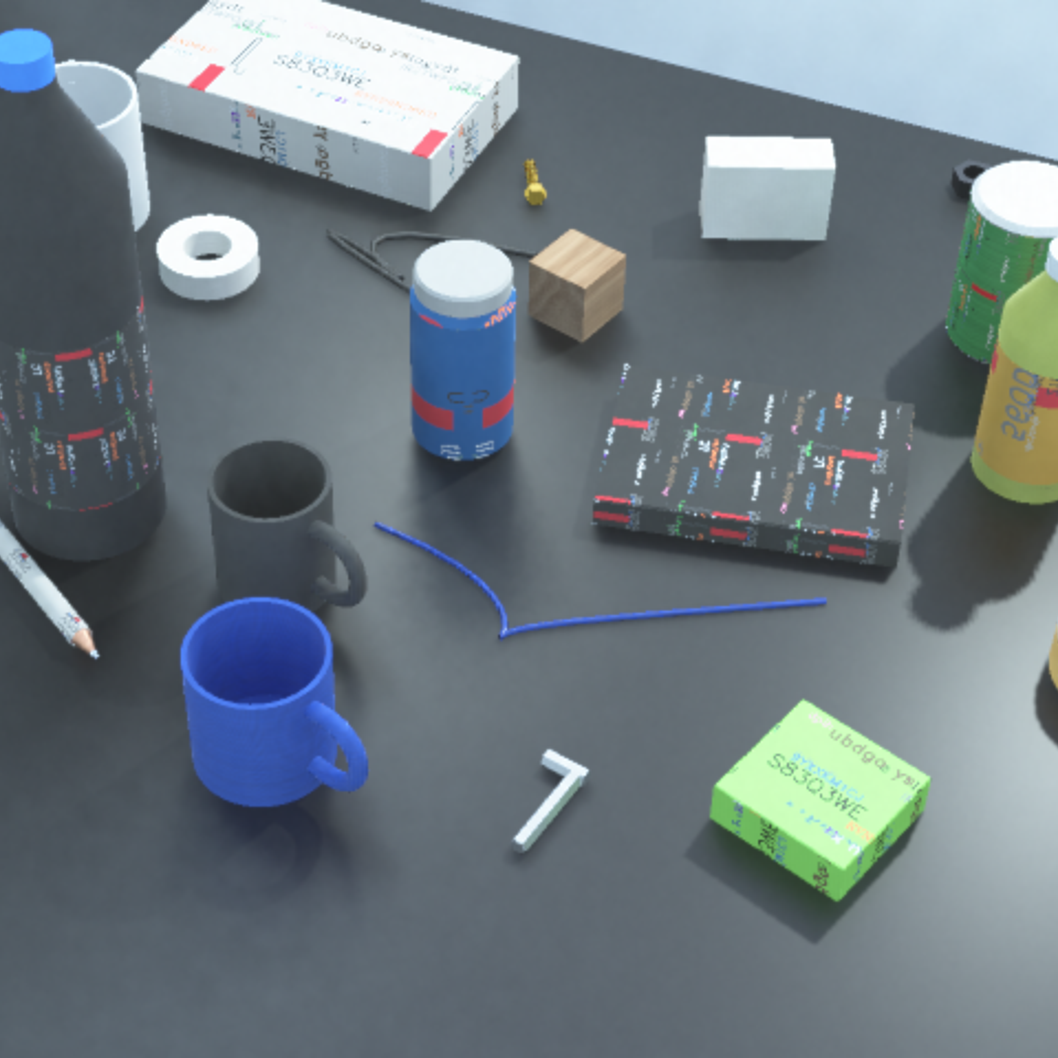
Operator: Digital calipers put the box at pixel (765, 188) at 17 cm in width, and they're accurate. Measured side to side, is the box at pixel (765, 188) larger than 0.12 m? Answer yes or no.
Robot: Yes
